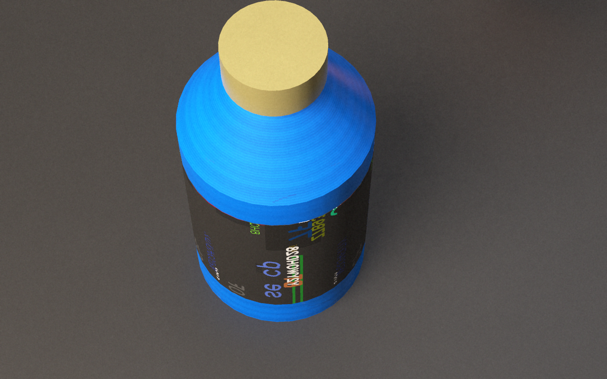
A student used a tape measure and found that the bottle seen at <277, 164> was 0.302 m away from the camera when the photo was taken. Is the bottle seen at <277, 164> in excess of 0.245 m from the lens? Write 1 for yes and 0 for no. 1
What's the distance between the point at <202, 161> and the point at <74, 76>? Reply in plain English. Straight line: 0.116 m.
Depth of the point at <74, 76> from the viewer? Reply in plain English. The depth is 0.411 m.
